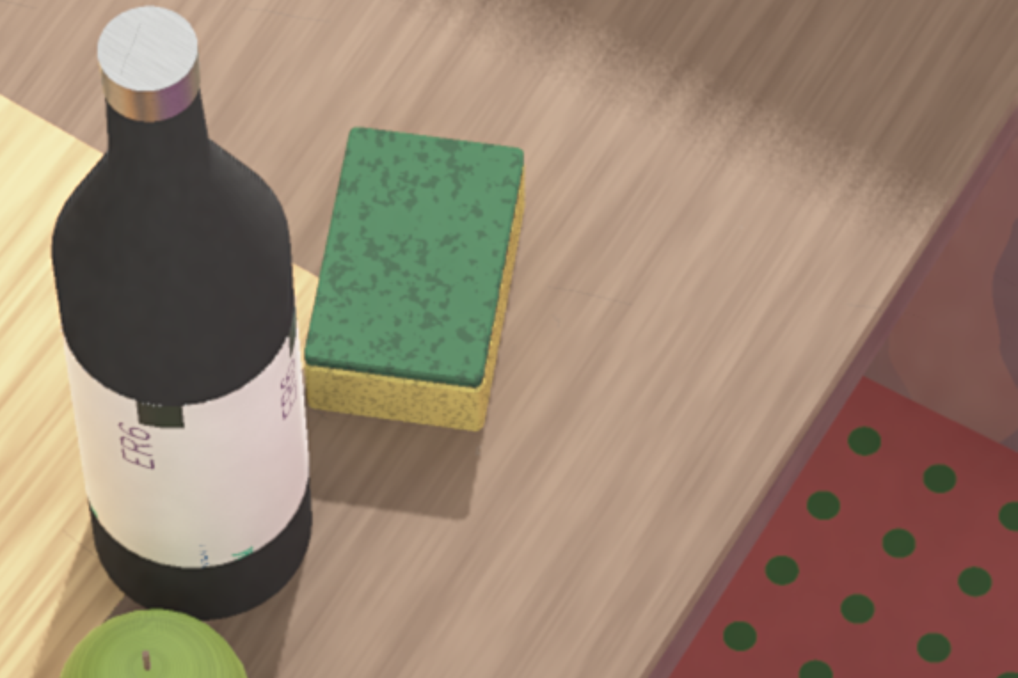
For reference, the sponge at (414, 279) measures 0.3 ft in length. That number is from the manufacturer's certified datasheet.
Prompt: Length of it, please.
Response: 0.3 ft

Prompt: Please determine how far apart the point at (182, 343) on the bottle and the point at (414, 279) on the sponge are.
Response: approx. 0.6 ft

